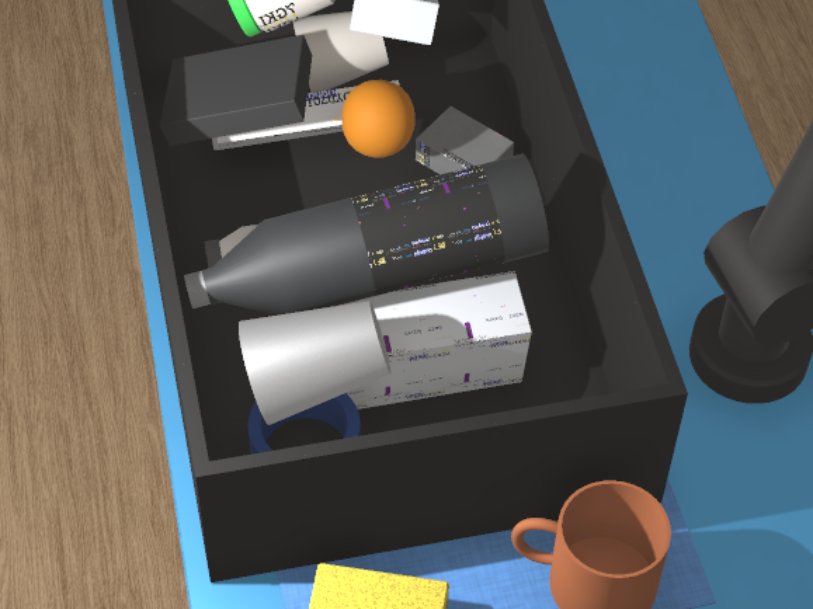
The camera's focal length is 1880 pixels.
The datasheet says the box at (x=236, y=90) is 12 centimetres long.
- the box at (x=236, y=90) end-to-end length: 12 centimetres
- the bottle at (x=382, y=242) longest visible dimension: 27 centimetres
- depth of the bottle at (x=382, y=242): 137 centimetres
